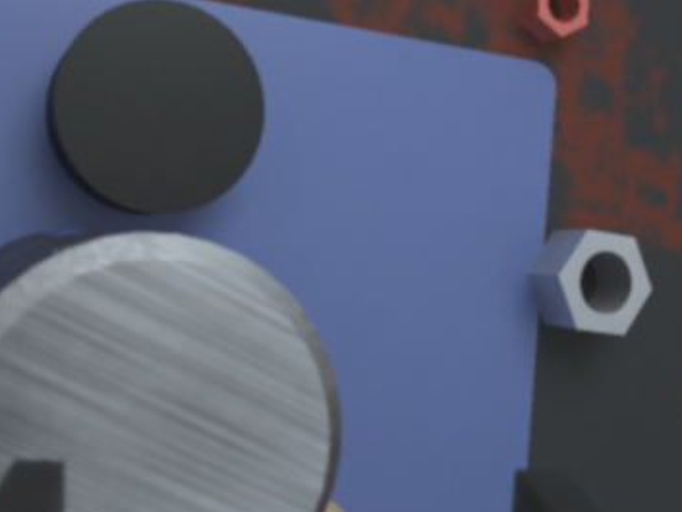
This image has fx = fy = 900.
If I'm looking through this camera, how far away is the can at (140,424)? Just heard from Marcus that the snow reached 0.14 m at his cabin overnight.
around 0.136 m
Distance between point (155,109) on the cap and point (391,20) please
around 0.091 m
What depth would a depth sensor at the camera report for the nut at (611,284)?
around 0.317 m
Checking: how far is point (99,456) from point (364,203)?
around 0.165 m
